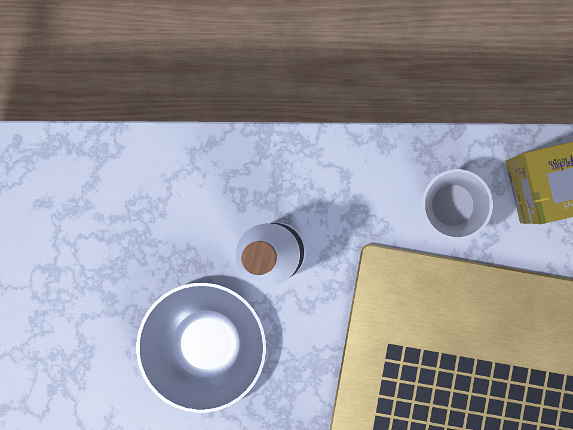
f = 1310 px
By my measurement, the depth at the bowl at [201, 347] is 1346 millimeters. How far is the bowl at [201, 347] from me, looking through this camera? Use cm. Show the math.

Depth: about 134.6 cm, as given
There's nothing to calculate: the depth is 134.6 cm.
